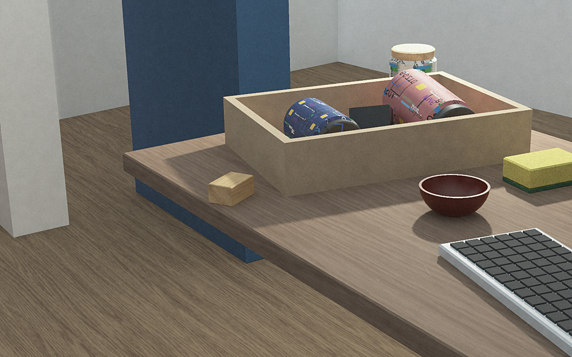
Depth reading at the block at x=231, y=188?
Roughly 4.3 ft.
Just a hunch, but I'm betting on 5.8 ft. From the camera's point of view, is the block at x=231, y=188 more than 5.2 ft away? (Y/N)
N
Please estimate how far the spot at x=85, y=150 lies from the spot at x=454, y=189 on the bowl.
Roughly 11.6 ft.
